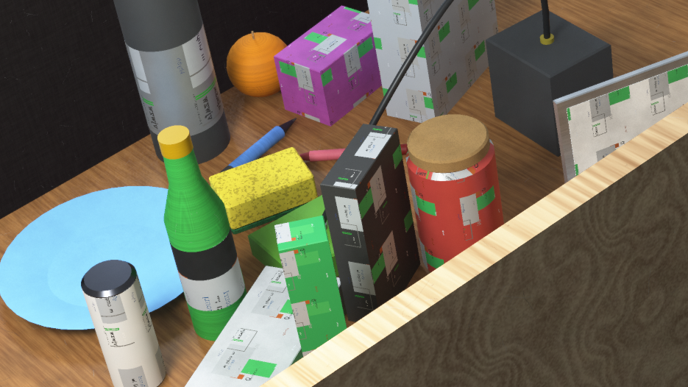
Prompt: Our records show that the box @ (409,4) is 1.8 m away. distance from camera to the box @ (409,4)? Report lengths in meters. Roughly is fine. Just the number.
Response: 1.8

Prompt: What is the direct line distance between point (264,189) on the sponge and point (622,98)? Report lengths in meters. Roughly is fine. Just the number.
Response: 0.4

